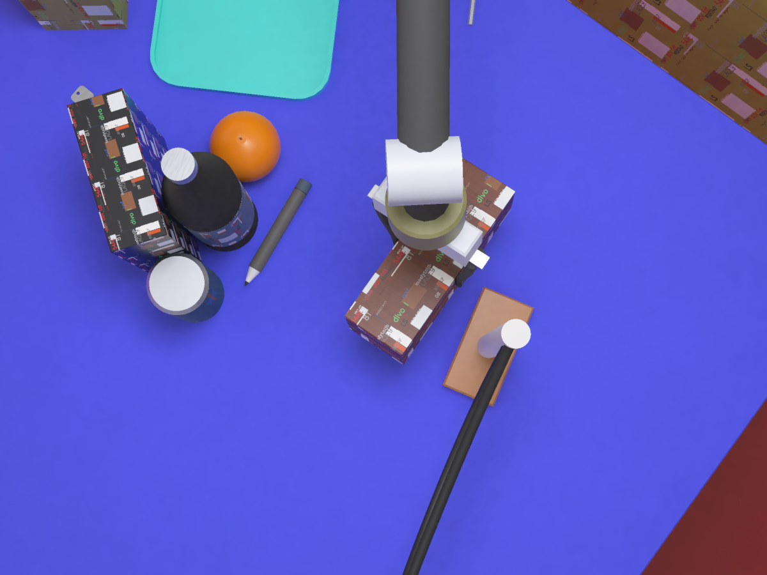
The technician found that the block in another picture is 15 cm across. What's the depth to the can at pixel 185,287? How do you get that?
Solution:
True size ~ 6.3 cm
Opposite edges: (171, 315), (199, 261)
Apparent size = sqrt((199 - 171)**2 + (315 - 261)**2) = 61 px
Focal length ~ 1080 px
Distance from the camera = focal length * true size / apparent size = 1080 * 6.3 / 61 = 111.5 cm
